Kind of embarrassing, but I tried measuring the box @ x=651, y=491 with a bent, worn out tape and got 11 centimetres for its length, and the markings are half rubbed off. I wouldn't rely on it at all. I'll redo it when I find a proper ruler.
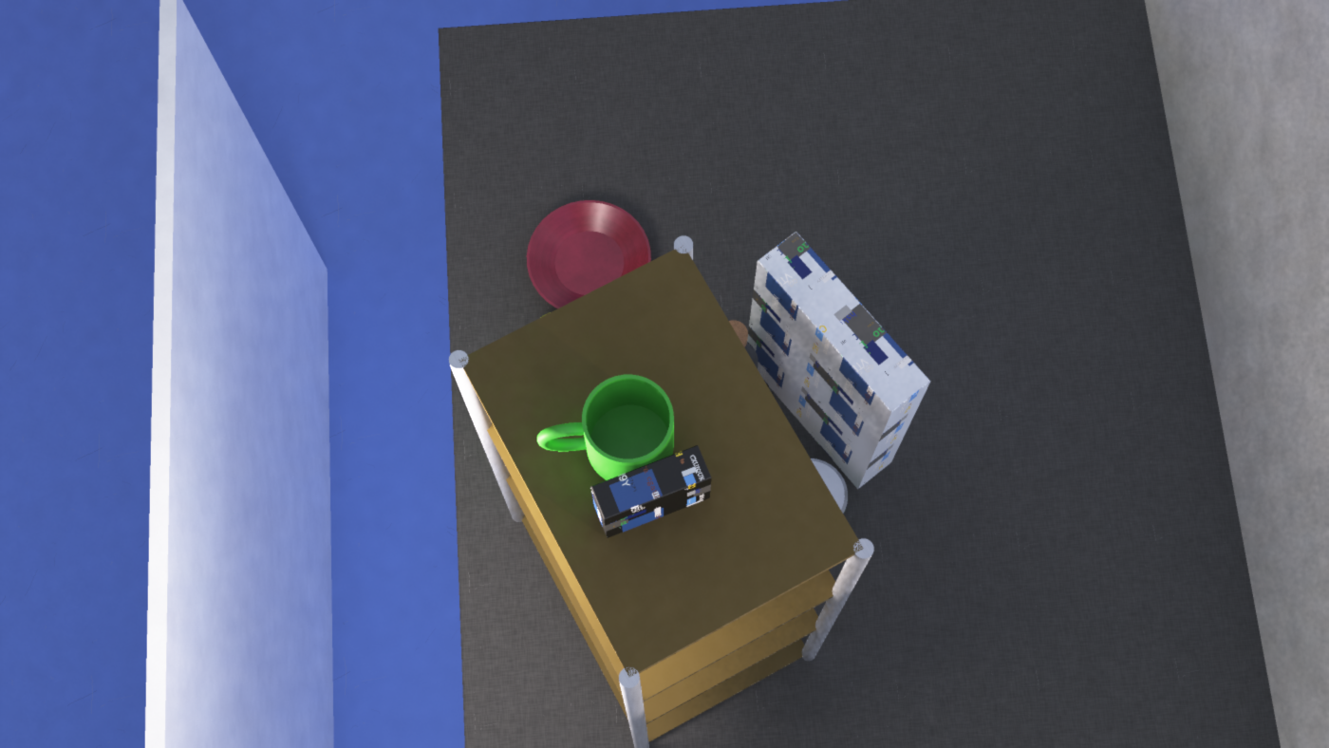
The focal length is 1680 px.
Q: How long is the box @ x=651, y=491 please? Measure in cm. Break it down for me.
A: Distance ≈ 127.2 cm
Endpoints: (597, 513), (707, 469)
Apparent size = √((707 - 597)² + (513 - 469)²) = 118 px
Physical size = distance · apparent size / focal length = 127.2 · 118 / 1680 = 8.9 cm
